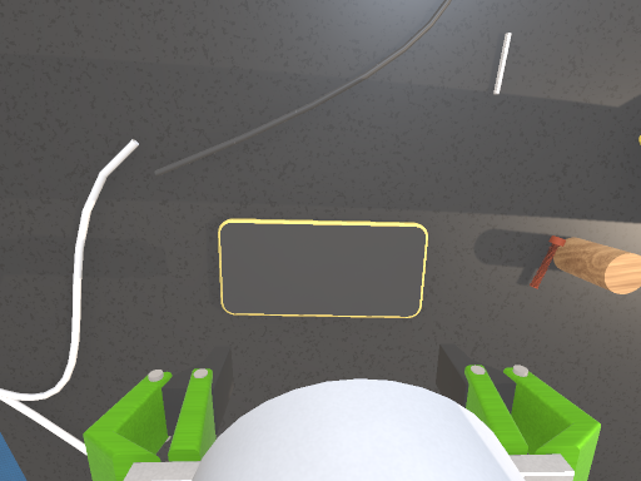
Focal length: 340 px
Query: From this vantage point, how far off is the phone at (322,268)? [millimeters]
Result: About 239mm
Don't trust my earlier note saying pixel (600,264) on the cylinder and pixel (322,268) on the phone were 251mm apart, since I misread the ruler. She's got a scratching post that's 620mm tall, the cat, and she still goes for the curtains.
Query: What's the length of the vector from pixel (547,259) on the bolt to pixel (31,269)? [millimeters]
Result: About 369mm
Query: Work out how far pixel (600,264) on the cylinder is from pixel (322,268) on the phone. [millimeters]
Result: About 172mm
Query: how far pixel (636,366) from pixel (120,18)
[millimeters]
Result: About 444mm
